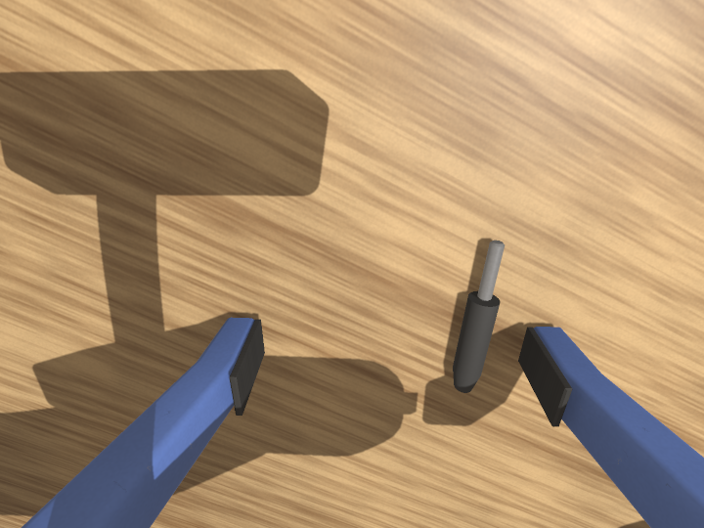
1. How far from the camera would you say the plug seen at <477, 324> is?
0.113 meters.
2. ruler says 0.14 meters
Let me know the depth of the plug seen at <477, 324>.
It's 0.14 meters.
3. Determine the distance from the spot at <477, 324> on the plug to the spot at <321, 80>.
Straight line: 0.098 meters.
